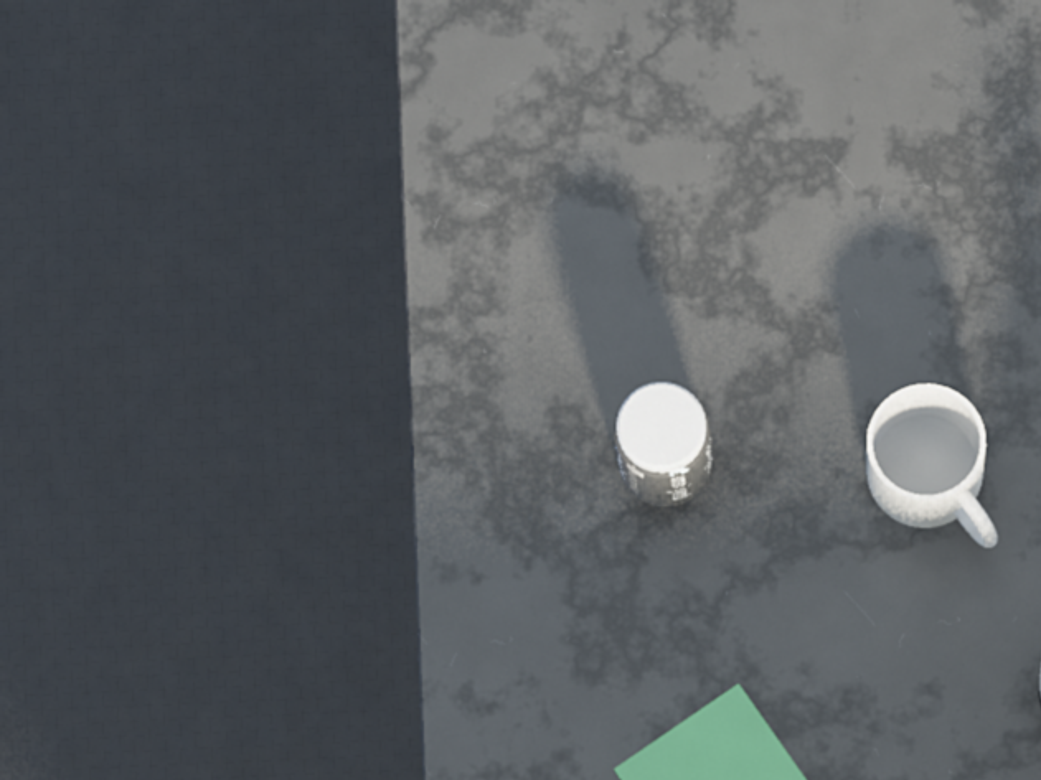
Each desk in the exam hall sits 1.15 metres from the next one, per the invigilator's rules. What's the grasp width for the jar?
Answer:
0.06 metres
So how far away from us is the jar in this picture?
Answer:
5.23 metres
